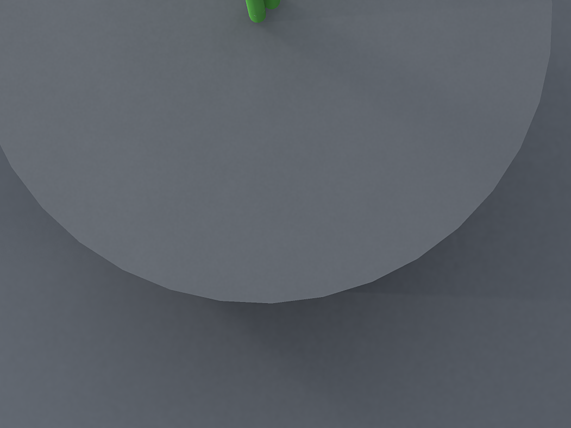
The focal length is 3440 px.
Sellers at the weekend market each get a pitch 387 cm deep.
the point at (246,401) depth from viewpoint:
92 cm
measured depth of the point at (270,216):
80 cm
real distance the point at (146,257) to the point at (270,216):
3 cm
